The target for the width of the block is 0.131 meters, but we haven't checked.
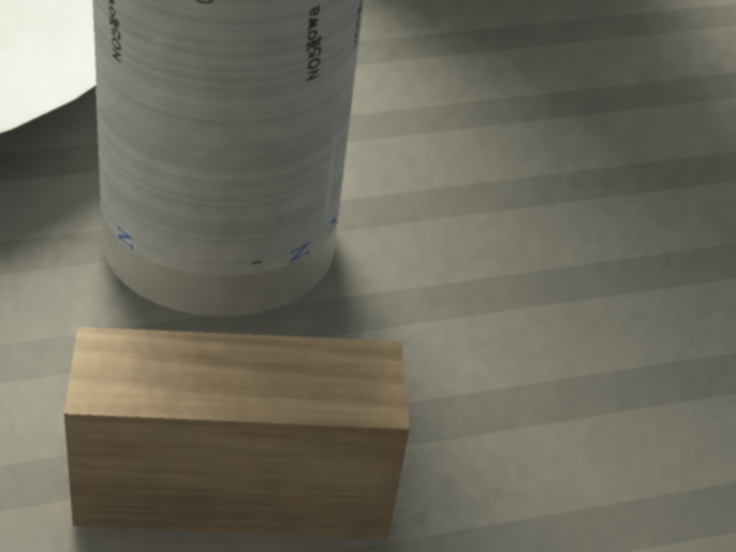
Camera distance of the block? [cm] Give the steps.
True size ≈ 4.8 cm
Edges: (231, 532), (240, 334)
Apparent size = √((240 - 231)² + (532 - 334)²) = 198 px
Focal length ≈ 1340 px
Depth = focal length · true size / apparent size = 1340 · 4.8 / 198 = 32.5 cm
